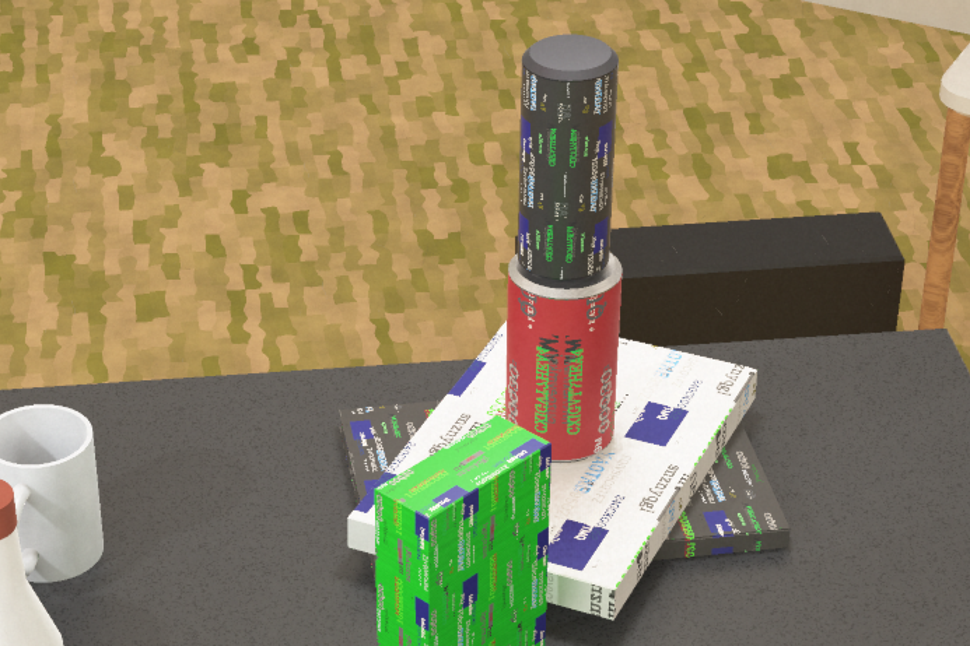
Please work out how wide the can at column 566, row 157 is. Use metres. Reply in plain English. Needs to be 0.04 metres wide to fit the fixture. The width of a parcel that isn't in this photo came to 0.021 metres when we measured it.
The can at column 566, row 157 has a width of 0.05 metres.
